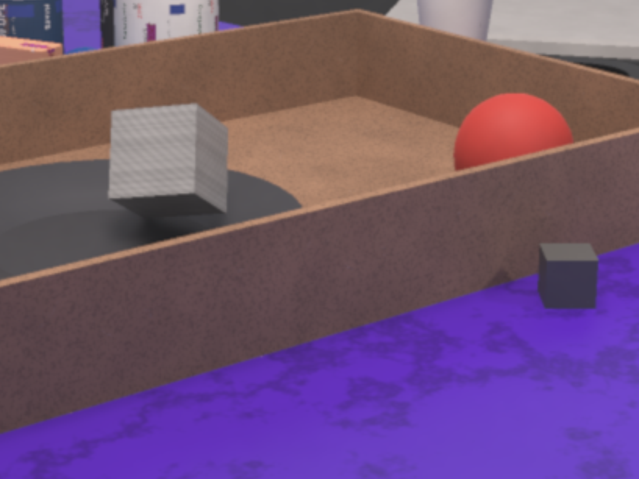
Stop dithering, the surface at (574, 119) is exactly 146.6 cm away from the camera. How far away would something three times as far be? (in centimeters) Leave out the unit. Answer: 439.8
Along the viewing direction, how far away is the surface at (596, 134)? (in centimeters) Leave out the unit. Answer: 144.9
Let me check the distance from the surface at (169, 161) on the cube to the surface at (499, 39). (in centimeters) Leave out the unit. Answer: 173.9
